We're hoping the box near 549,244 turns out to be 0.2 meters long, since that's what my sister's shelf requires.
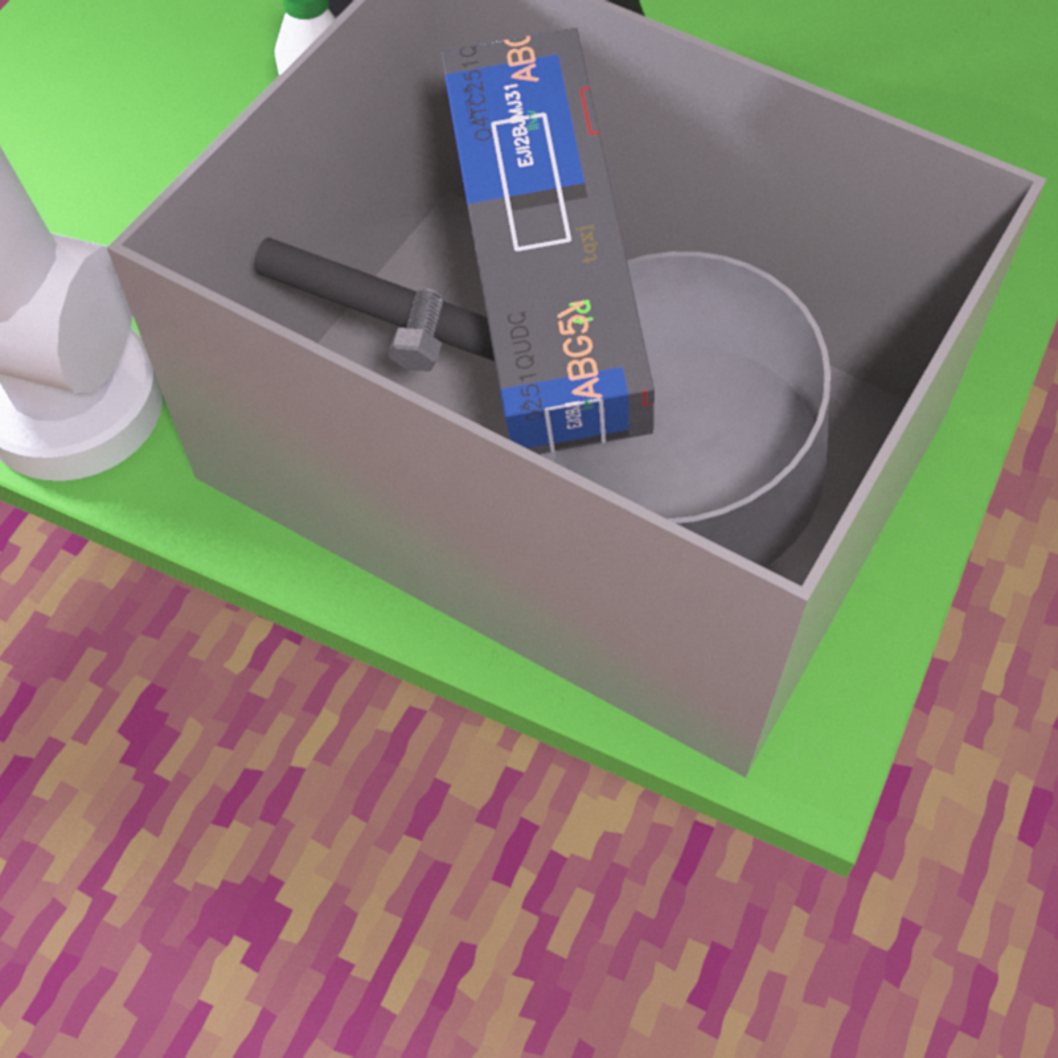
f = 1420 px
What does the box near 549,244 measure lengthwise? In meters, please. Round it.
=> 0.23
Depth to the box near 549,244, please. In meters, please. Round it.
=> 0.73
